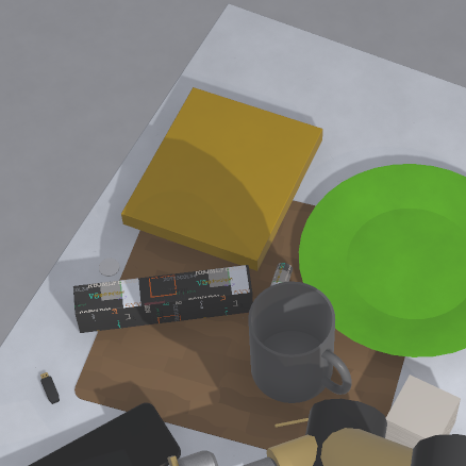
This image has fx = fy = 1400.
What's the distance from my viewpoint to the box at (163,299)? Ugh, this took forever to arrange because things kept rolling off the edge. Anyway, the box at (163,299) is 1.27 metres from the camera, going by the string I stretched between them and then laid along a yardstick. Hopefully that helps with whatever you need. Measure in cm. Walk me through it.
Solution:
Distance ≈ 127.0 cm, as given
There's nothing to calculate: the depth is 127.0 cm.
